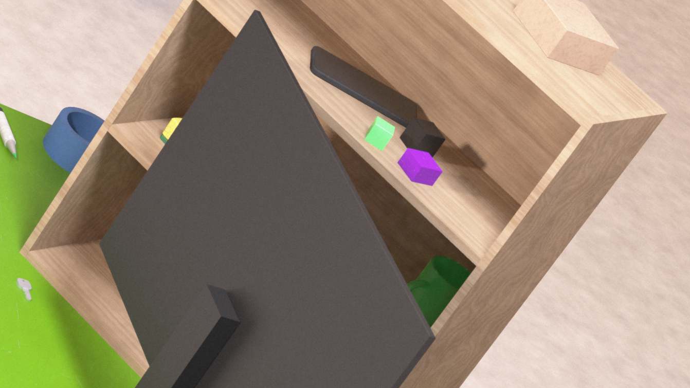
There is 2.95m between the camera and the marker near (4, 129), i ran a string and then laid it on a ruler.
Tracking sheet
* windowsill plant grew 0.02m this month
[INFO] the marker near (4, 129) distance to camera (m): 2.95
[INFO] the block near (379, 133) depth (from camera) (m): 2.56
